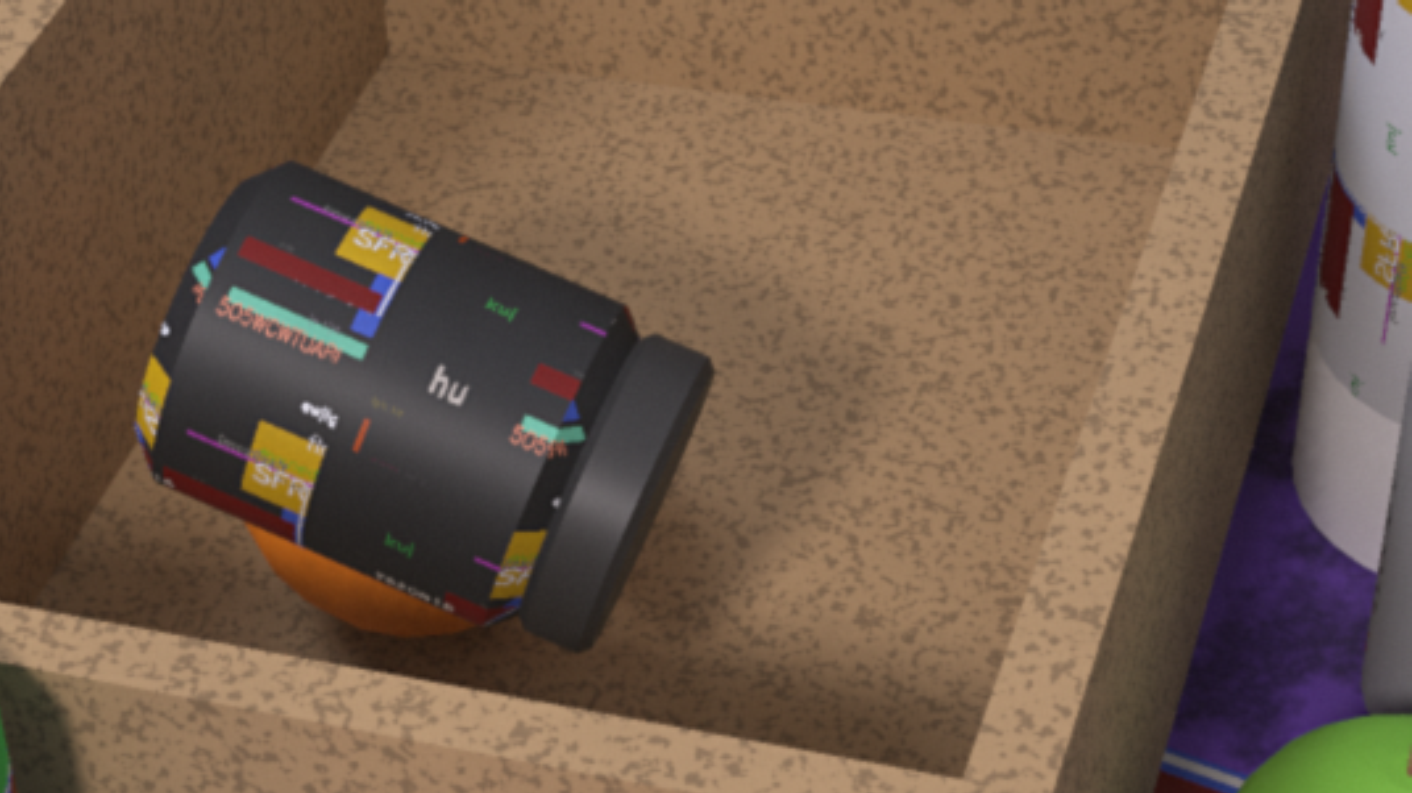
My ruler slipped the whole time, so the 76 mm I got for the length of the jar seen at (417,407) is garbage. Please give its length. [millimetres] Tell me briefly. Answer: The overall length of the jar seen at (417,407) works out to 96 mm.
